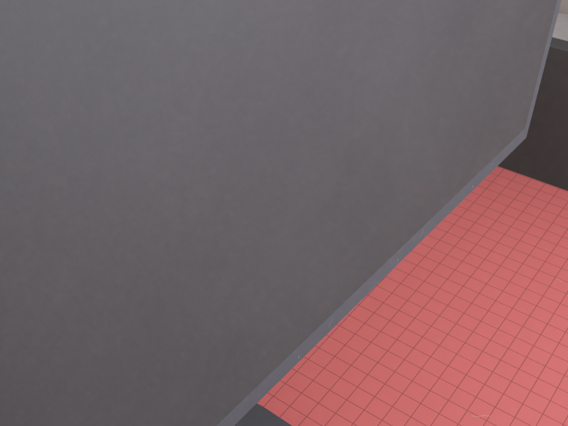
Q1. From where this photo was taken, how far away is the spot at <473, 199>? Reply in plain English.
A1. Roughly 25.1 inches from the viewpoint.

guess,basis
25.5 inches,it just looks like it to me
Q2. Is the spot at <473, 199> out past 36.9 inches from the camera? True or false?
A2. false

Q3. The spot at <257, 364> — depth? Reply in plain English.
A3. 10.7 inches from the camera.

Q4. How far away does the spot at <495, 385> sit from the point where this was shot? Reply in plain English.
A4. Maybe 18.7 inches.

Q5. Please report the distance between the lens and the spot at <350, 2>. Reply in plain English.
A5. Maybe 8.9 inches.

